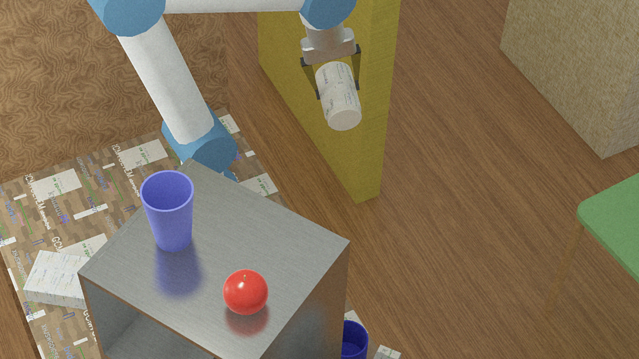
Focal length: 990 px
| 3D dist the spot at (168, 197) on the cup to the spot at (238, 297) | 0.19 meters |
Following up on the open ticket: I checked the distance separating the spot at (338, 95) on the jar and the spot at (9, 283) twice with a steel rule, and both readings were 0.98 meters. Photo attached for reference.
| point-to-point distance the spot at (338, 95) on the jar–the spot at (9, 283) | 0.98 meters |
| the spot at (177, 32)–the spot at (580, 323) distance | 1.68 meters |
